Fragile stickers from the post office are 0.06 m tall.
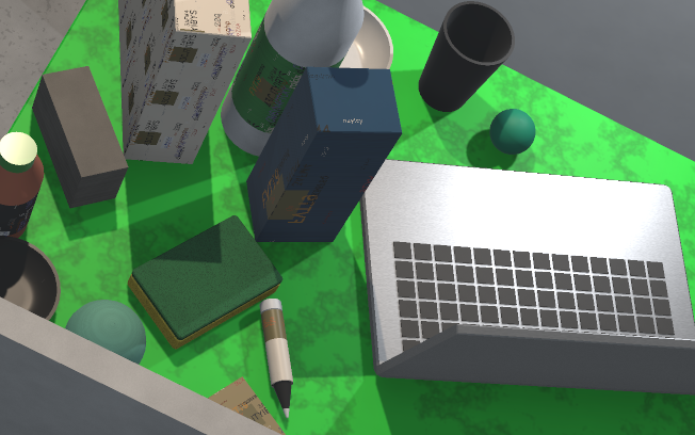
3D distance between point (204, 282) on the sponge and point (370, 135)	0.2 m
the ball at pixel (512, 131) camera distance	1.77 m
